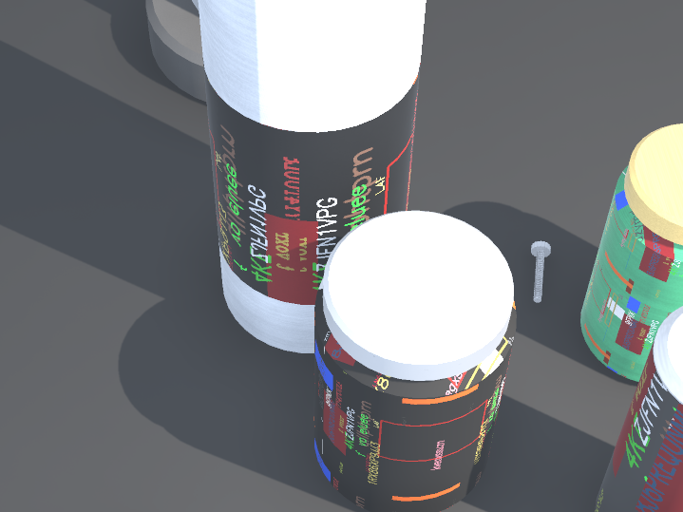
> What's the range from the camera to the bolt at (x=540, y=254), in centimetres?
66.9 cm.
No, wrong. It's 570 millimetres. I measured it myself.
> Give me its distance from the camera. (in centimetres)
57 cm.
